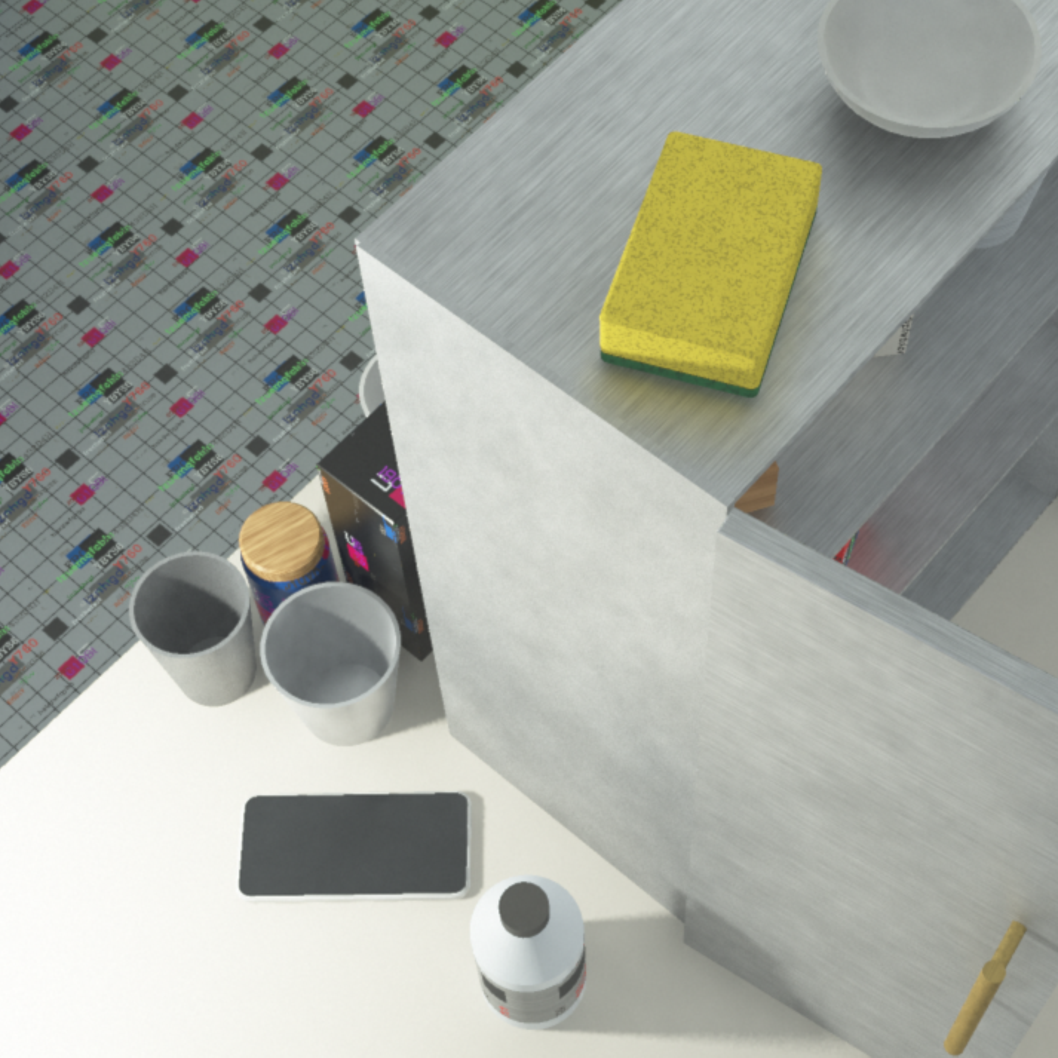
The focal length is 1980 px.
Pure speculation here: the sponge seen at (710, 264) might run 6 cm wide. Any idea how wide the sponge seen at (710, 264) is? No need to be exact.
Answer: 7 cm
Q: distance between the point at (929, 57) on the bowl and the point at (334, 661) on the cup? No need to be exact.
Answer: 64 cm
